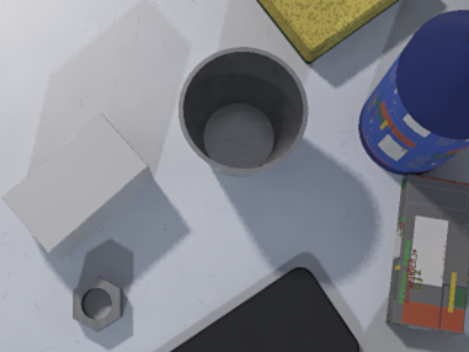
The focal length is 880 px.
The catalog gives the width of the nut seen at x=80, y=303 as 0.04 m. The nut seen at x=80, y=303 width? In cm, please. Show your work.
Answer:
Real size = 4.0 cm, as given
Answer: 4.0 cm
